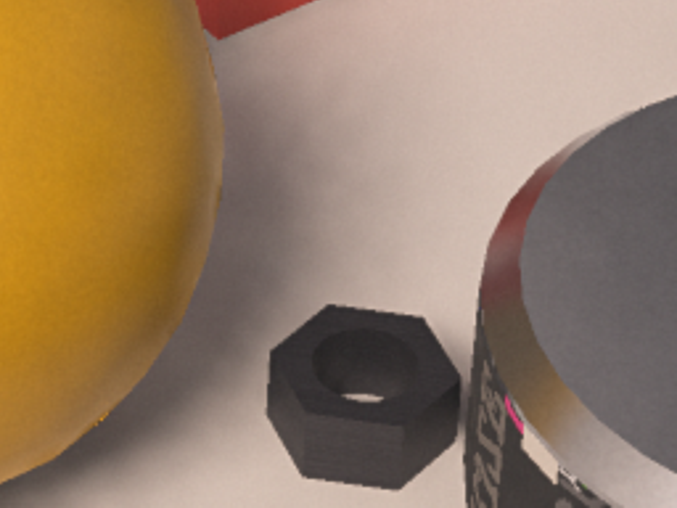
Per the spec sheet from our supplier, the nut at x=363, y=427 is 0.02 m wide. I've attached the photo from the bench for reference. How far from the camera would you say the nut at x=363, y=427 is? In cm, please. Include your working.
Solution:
Actual size = 2.0 cm (as stated)
Opposite edges: (269, 385), (457, 410)
Size in the image = √((457 - 269)² + (410 - 385)²) = 190 px
Focal length ≈ 4400 px
Distance from the camera = focal length · actual size / size in the image = 4400 · 2.0 / 190 = 46.3 cm
